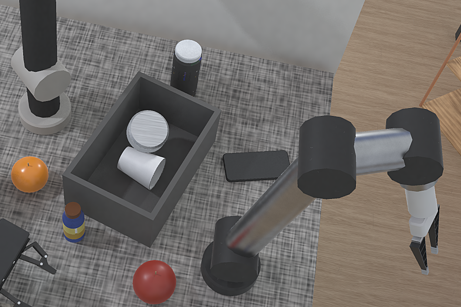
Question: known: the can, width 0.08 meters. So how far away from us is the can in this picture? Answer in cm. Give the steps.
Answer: True size ≈ 8.0 cm (given)
Opposite edges: (130, 121), (164, 141)
Size in pixels = √((164 - 130)² + (141 - 121)²) = 39 px
Focal length ≈ 760 px
Depth = focal length · true size / size in pixels = 760 · 8.0 / 39 = 155.9 cm
